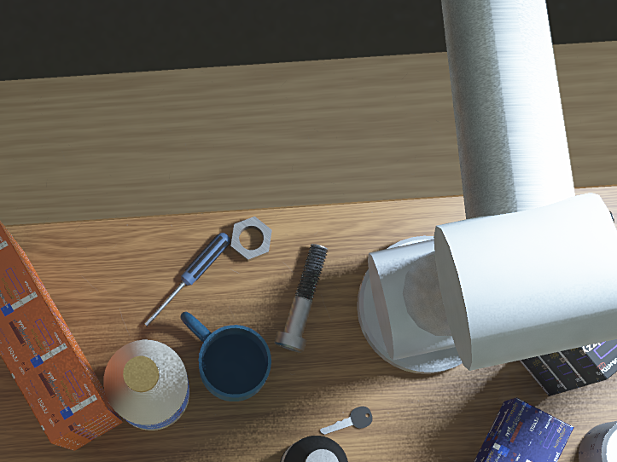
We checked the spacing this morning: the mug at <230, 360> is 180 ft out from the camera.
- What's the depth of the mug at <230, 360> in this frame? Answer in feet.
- Roughly 6.3 ft. The 180 ft figure must have the wrong number or unit.
